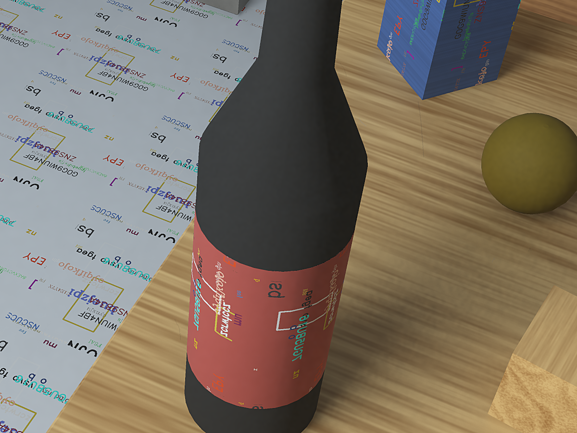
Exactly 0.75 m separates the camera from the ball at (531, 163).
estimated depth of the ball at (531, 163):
0.75 m.
